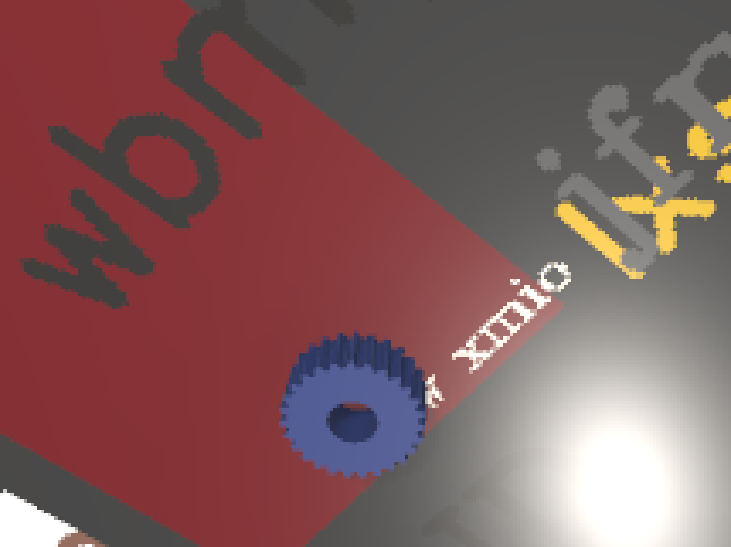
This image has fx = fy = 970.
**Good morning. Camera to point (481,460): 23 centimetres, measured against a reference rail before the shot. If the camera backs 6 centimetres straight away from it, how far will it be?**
29 centimetres

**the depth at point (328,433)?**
21 centimetres

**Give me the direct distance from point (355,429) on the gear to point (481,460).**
3 centimetres

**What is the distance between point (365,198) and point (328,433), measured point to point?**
5 centimetres

